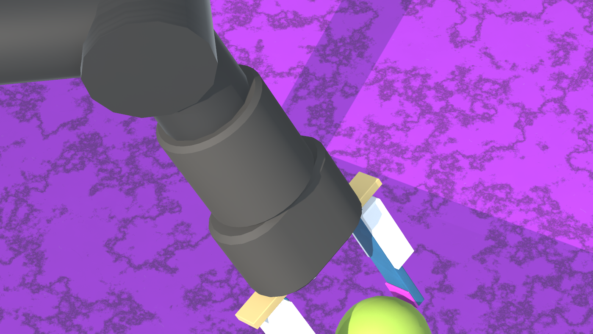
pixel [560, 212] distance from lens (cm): 239.8
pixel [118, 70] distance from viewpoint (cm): 92.7
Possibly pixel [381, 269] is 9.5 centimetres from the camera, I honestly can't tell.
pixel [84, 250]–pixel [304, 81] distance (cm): 44.1
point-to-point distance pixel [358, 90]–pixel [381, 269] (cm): 144.3
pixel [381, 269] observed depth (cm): 113.3
